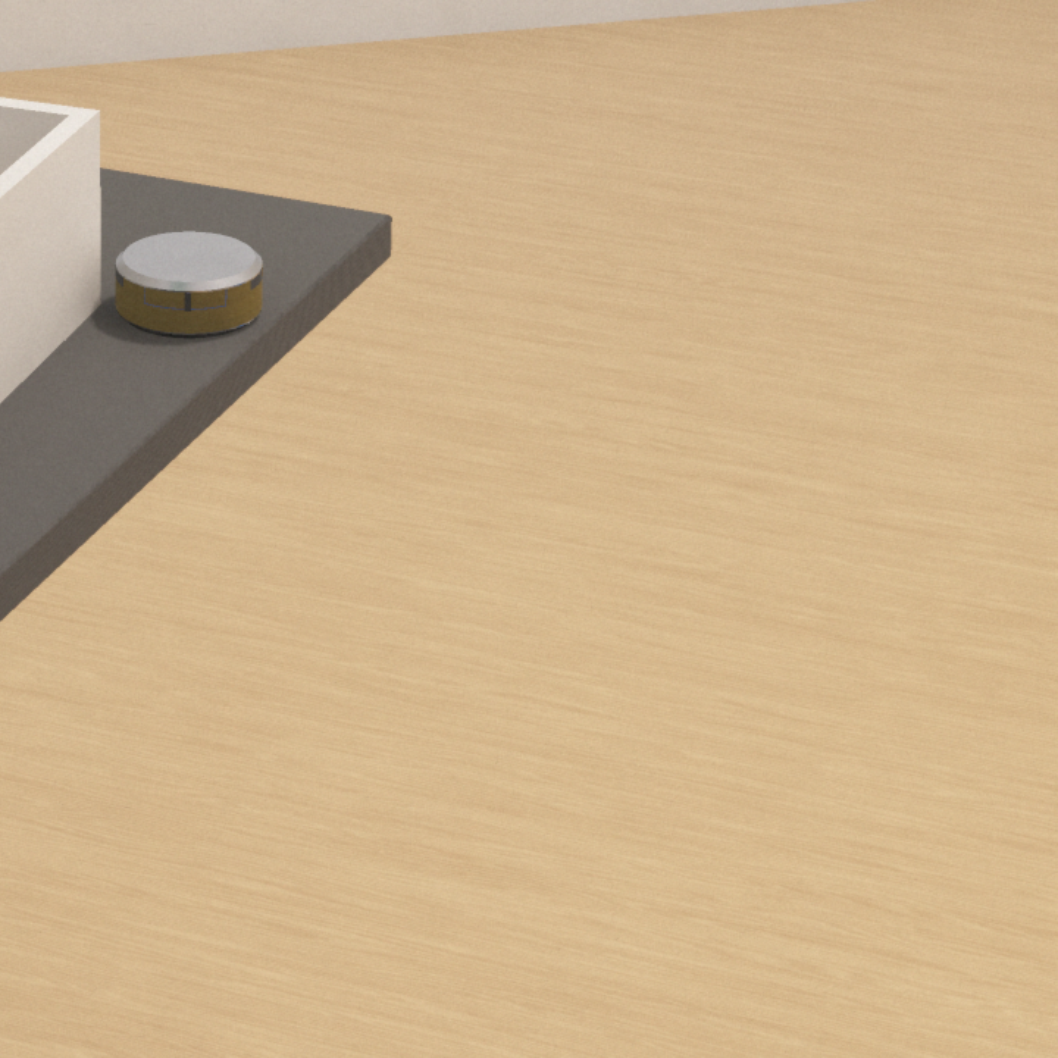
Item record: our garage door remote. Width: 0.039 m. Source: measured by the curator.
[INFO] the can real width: 0.08 m
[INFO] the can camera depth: 2.38 m
